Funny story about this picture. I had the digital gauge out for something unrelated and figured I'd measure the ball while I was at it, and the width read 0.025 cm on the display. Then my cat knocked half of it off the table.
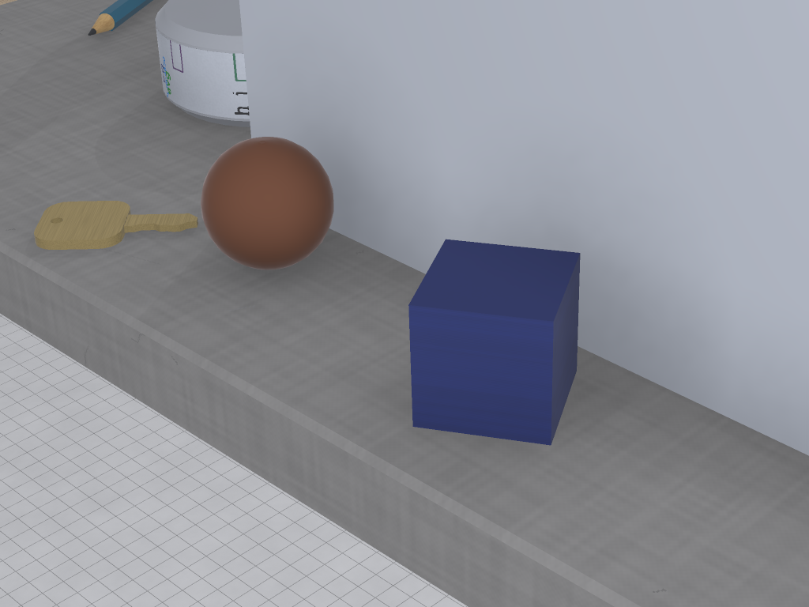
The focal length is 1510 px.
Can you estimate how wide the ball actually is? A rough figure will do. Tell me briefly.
About 4 cm, going by the photo. Is 0.025 cm a typo?

